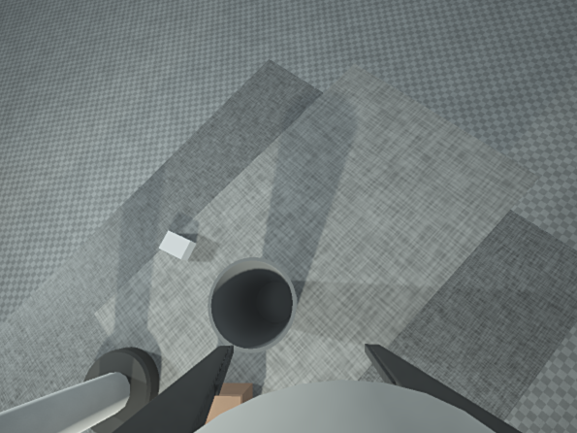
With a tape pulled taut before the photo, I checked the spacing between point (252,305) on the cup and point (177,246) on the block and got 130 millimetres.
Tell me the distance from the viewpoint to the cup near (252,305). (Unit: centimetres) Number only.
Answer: 32
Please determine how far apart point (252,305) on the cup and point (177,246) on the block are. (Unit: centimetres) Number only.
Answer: 13
